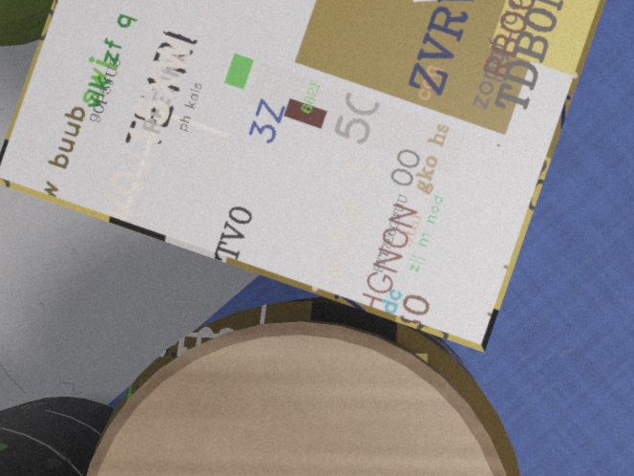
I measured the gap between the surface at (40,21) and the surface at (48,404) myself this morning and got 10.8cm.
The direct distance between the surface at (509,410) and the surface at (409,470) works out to 15.9cm.
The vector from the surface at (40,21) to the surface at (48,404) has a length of 10.8cm.
